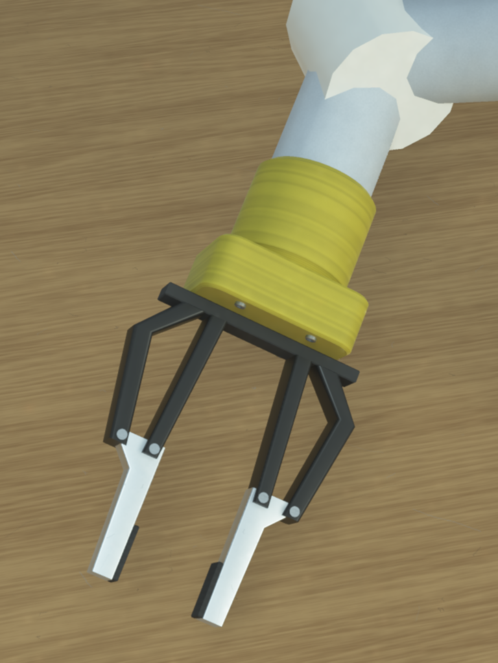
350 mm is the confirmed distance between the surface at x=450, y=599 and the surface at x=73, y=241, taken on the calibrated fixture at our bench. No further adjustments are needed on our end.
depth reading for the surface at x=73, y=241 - 1039 mm.
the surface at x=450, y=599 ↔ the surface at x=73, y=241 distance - 350 mm.
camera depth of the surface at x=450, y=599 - 824 mm.
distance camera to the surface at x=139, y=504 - 700 mm.
